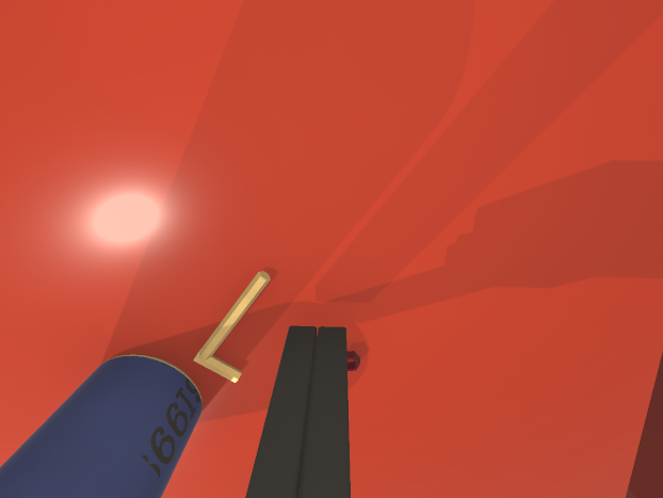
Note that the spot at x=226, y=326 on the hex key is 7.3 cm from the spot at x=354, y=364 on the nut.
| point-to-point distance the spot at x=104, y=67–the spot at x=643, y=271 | 25.1 cm |
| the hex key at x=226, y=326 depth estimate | 15.6 cm |
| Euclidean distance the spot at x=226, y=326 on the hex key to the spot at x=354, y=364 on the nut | 7.3 cm |
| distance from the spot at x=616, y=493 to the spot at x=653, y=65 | 27.3 cm |
